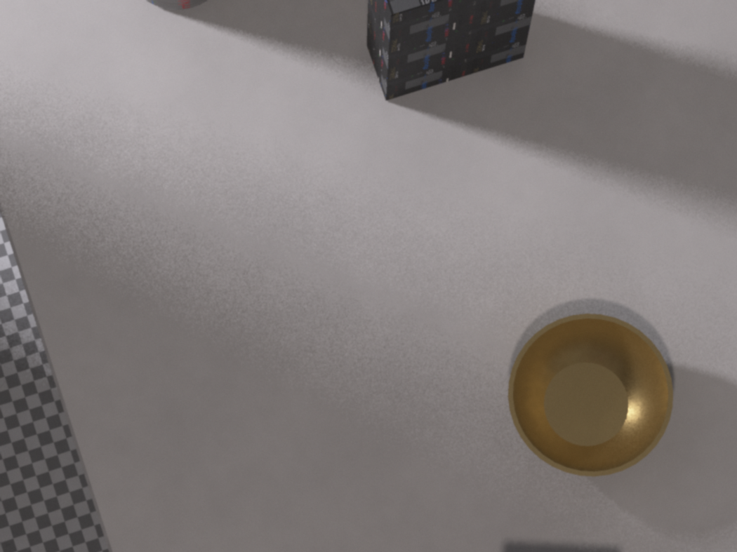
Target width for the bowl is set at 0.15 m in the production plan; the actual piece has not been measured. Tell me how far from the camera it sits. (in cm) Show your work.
Actual span ≈ 9.8 cm
Opposite edges: (508, 394), (672, 394)
Apparent span = 672 - 508 = 164 px
Focal length ≈ 2900 px
Distance = focal length * actual span / apparent span = 2900 * 9.8 / 164 = 173.3 cm
